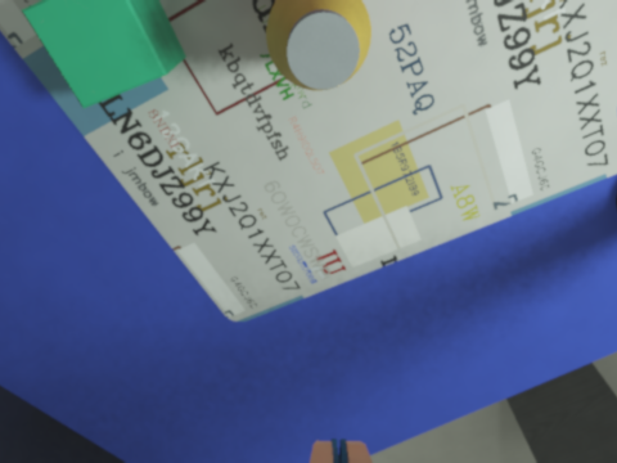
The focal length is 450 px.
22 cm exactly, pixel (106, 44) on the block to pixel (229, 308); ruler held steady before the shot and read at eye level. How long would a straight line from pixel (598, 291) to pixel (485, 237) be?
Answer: 12 cm
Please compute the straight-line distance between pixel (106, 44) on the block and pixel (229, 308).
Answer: 22 cm
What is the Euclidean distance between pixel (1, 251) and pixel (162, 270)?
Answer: 12 cm
